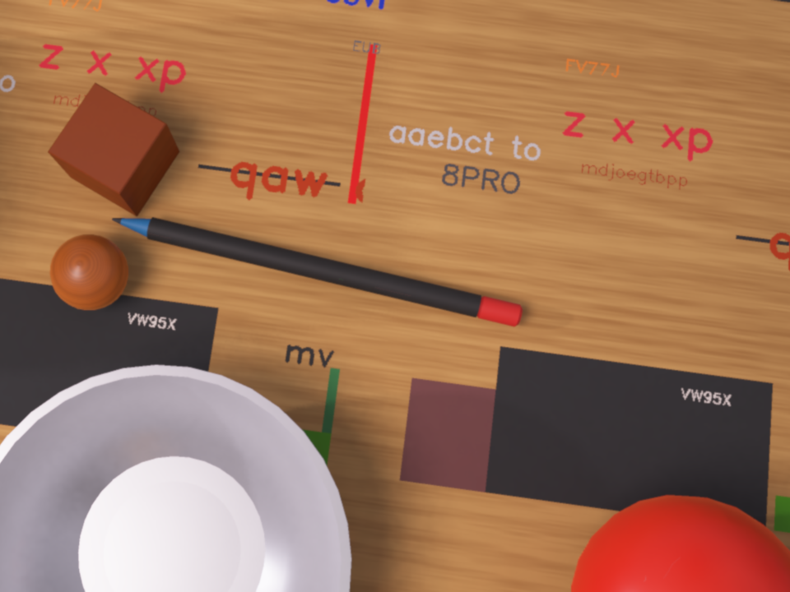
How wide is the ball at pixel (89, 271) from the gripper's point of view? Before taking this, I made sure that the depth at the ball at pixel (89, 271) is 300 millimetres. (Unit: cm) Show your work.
Distance ≈ 30.0 cm (given)
Edge pixels: (50, 272), (127, 272)
Size in the image = 127 − 50 = 77 px
Focal length ≈ 900 px
Physical size = distance × size in the image ÷ focal length = 30.0 × 77 ÷ 900 = 2.6 cm
